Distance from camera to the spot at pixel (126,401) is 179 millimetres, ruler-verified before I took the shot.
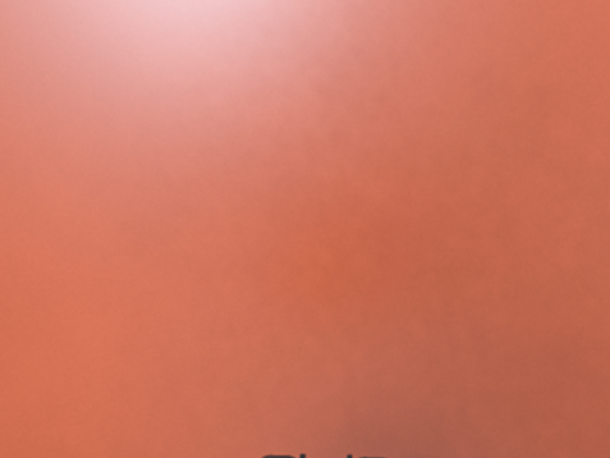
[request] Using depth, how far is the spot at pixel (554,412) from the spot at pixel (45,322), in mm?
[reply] About 115 millimetres
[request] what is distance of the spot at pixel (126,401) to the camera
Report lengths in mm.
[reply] 179 millimetres
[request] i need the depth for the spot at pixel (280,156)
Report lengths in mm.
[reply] About 166 millimetres
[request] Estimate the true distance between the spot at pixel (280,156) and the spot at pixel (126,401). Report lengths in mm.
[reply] About 65 millimetres
